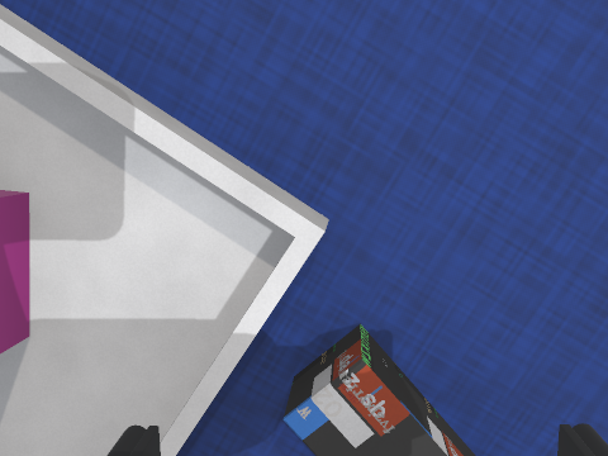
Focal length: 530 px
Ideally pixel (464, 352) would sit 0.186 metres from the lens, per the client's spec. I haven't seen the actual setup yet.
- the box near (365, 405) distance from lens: 0.168 metres.
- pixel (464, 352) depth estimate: 0.197 metres.
